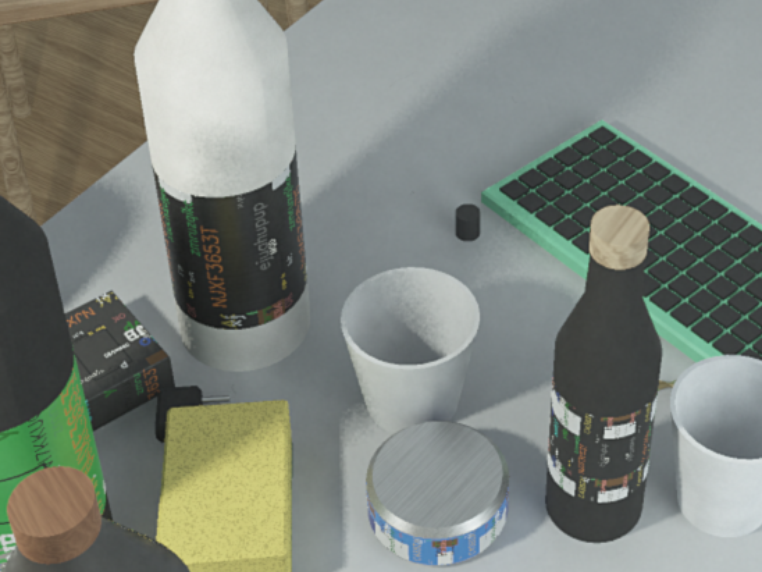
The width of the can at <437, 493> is 8.2cm.
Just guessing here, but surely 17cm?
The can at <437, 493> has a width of 8.2cm.
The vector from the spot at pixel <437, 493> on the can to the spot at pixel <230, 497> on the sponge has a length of 11.9cm.
